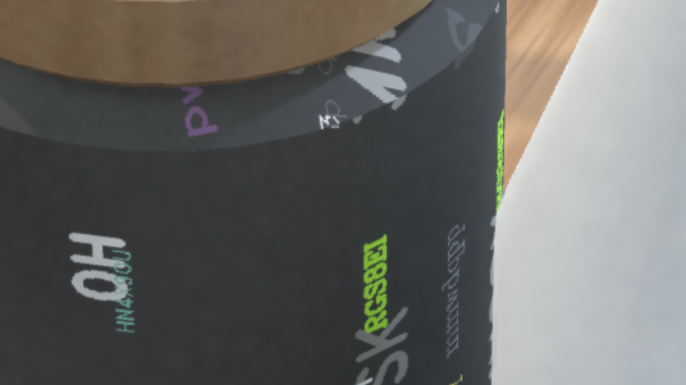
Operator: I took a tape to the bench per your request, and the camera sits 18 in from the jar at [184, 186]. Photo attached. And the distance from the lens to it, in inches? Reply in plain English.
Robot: The jar at [184, 186] is at a depth of 18 in.
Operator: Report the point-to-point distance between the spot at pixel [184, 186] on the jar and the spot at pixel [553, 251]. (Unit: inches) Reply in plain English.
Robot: The direct distance between the spot at pixel [184, 186] on the jar and the spot at pixel [553, 251] works out to 2.2 in.
